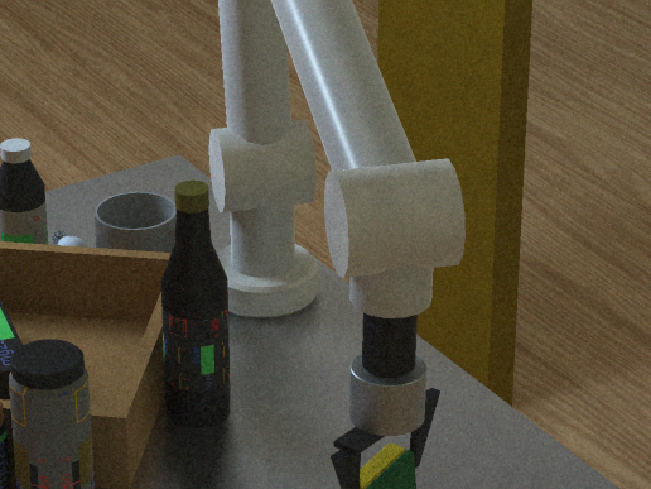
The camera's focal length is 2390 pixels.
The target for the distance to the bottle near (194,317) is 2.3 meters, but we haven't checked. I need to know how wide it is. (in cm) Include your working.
Distance from the camera ≈ 213.8 cm
Endpoints: (161, 305), (227, 303)
Size in pixels = √((227 − 161)² + (305 − 303)²) = 66 px
Physical size = distance from the camera × size in pixels / focal length = 213.8 × 66 / 2390 = 5.9 cm
